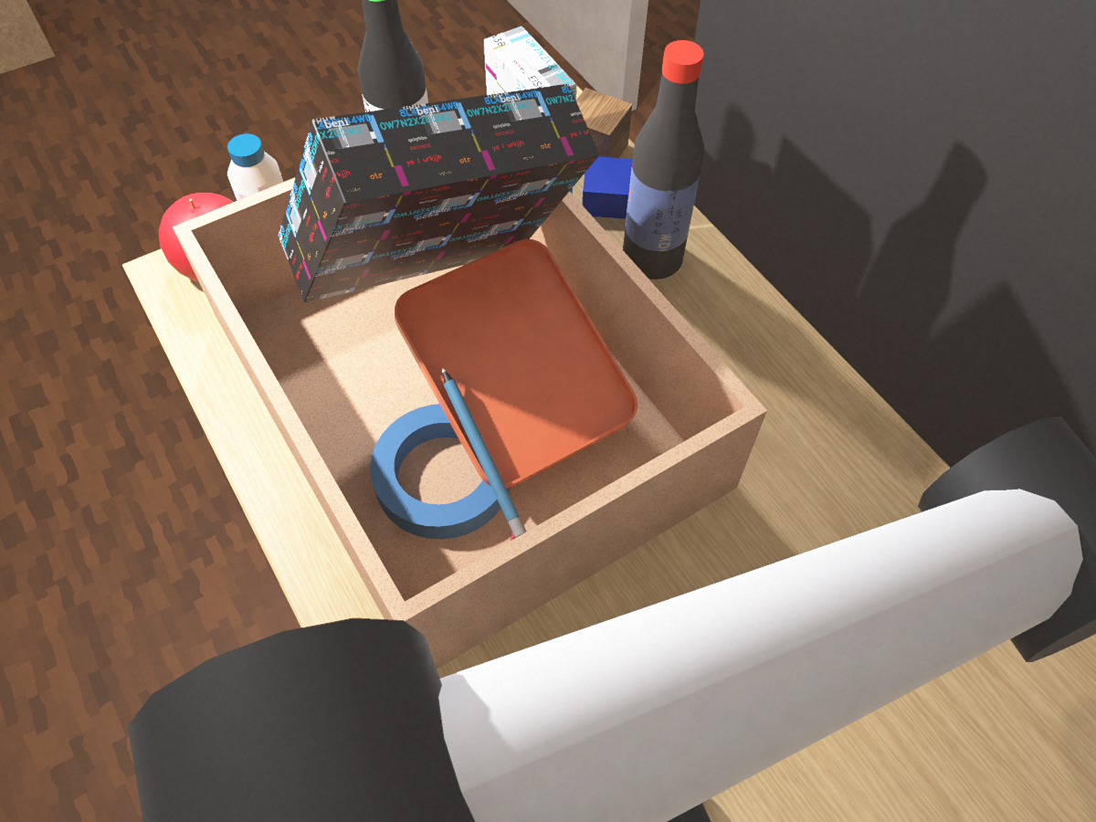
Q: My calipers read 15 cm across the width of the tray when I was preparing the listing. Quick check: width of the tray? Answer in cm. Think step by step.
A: True size = 15.0 cm (as stated)
There's nothing to calculate: the width is 15.0 cm.
